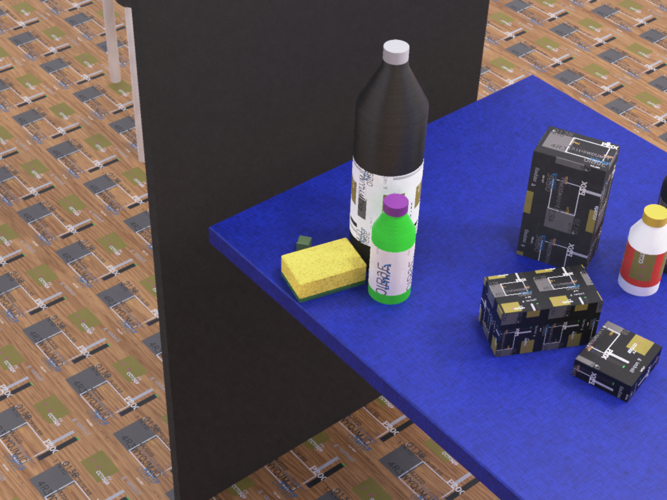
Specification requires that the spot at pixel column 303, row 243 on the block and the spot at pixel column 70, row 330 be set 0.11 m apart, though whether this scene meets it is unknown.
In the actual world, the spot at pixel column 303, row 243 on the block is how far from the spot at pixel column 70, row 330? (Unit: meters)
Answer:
About 1.1 m, straight-line.
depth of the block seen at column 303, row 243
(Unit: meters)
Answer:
That's 1.59 m.
